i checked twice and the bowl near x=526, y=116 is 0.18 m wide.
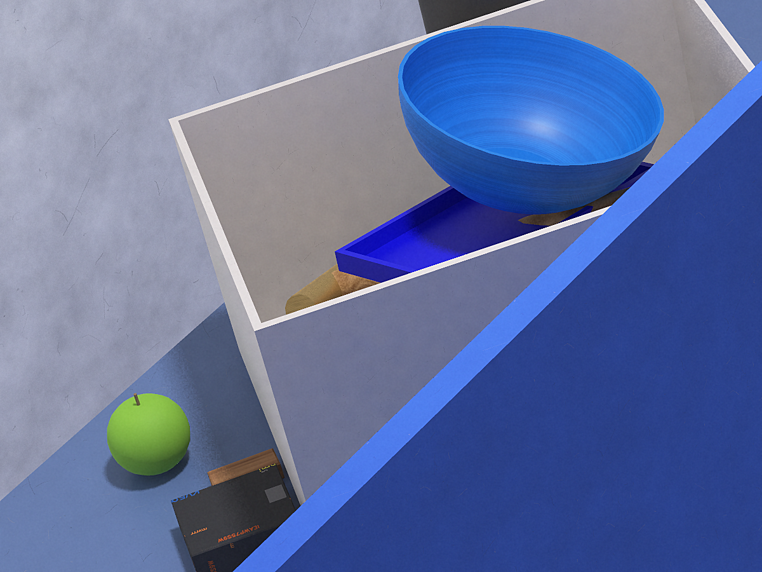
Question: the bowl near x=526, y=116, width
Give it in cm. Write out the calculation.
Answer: Real span = 18.0 cm (from the question)
So the width is 18.0 cm.
